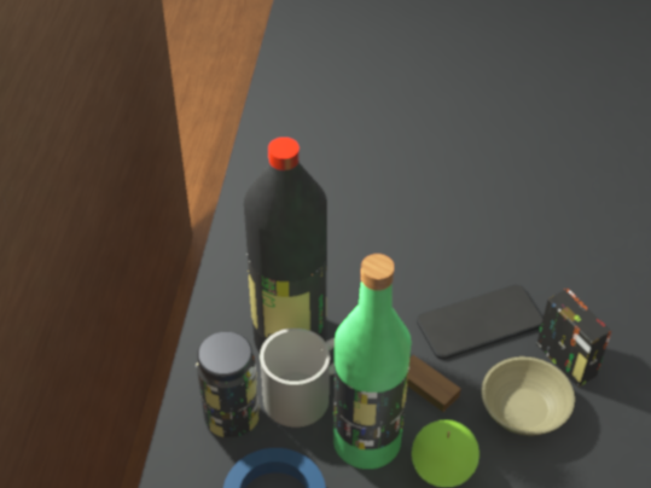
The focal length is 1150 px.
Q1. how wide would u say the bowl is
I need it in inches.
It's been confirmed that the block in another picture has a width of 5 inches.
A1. 4

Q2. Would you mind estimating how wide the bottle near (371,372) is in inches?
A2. 2.9

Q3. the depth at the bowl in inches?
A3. 52.4

